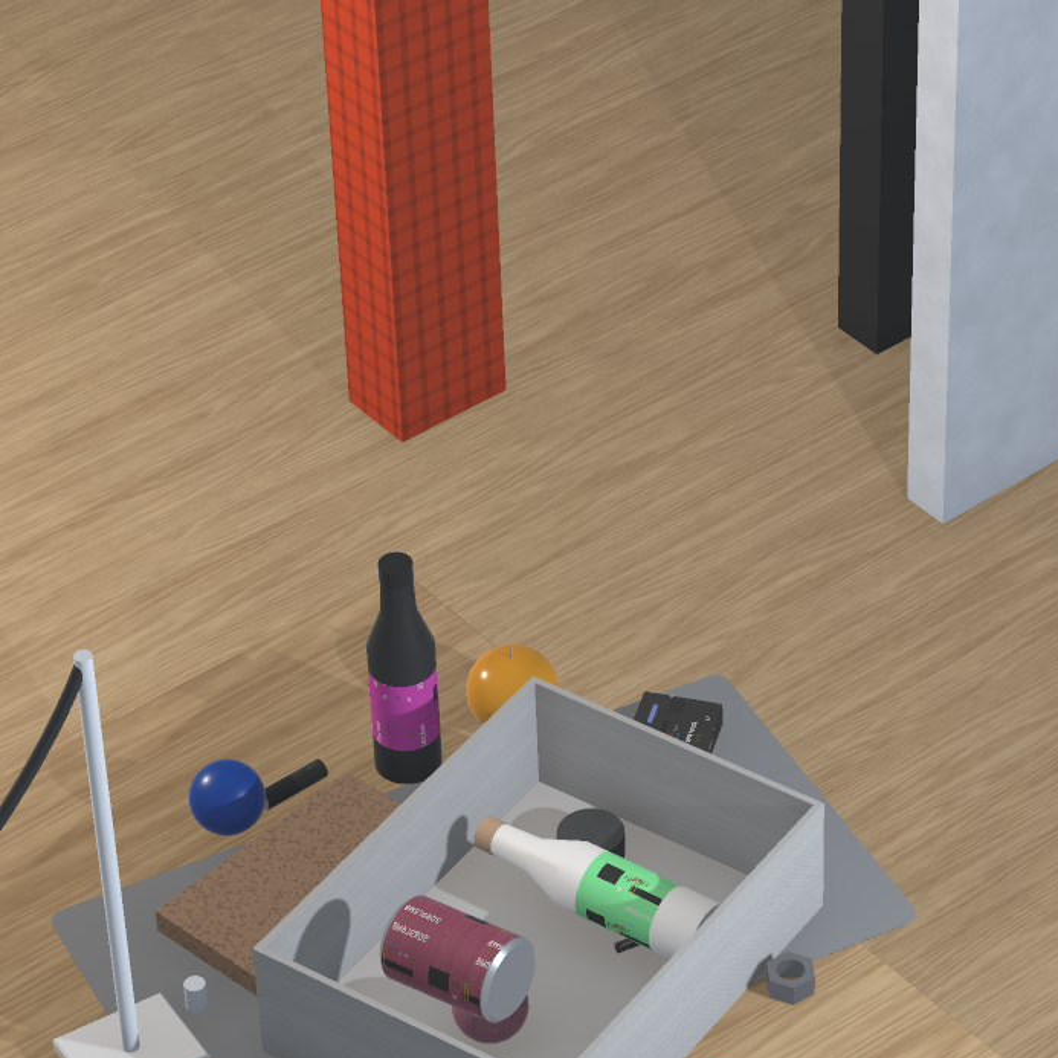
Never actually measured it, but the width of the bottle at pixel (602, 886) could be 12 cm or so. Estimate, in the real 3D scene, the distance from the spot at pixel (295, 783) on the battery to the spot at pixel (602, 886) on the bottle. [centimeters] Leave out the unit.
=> 34
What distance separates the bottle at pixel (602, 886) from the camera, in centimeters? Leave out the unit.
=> 405
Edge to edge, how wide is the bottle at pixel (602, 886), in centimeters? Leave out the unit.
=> 6
